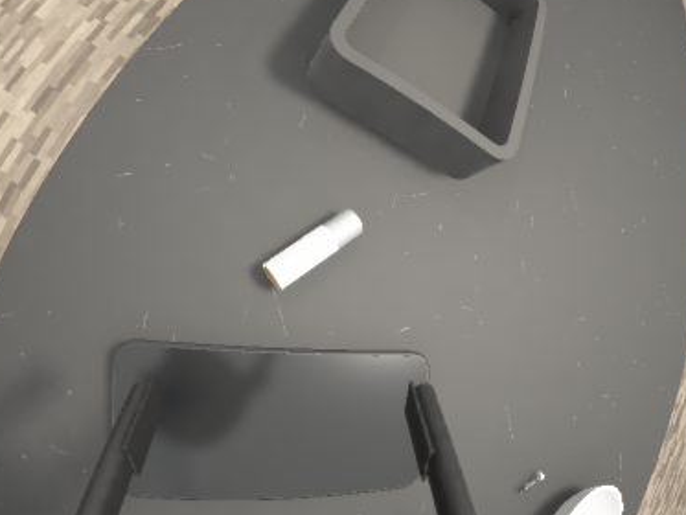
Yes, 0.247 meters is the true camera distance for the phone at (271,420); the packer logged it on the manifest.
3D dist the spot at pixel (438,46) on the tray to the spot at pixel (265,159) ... 0.193 meters.
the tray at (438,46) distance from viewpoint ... 0.338 meters.
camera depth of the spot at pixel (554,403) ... 0.342 meters.
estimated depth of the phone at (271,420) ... 0.247 meters.
